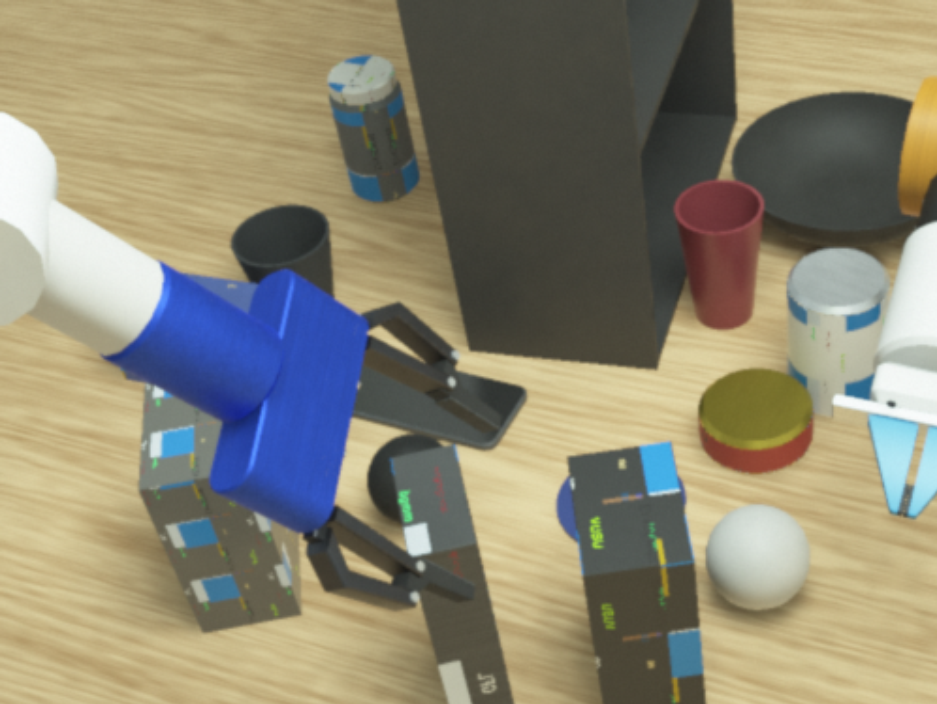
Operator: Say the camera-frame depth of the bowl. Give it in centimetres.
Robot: approximately 139.4 cm
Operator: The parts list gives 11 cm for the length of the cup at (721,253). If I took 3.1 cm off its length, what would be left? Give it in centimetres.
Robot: 7.9 cm
